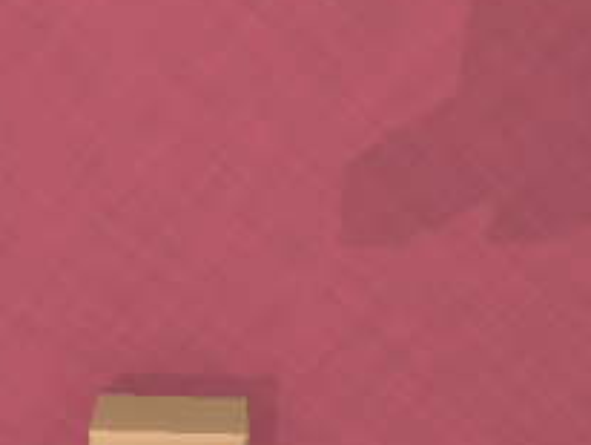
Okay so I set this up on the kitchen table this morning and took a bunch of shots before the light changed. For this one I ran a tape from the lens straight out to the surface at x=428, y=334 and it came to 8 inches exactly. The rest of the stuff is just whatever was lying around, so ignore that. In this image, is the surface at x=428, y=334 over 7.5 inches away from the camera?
yes
